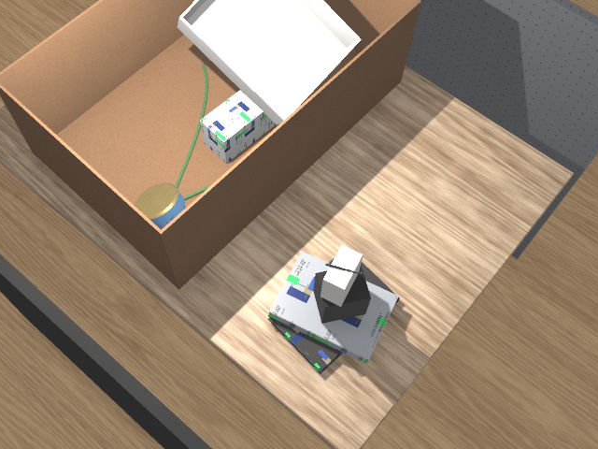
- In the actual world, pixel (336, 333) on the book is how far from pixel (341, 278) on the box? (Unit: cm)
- The segment joining pixel (336, 333) on the book and pixel (341, 278) on the box has a length of 15.2cm.
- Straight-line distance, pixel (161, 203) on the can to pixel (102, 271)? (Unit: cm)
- Pixel (161, 203) on the can and pixel (102, 271) are 90cm apart.
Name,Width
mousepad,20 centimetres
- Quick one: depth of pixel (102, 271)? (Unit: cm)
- The camera sees pixel (102, 271) at a depth of 204.1cm.
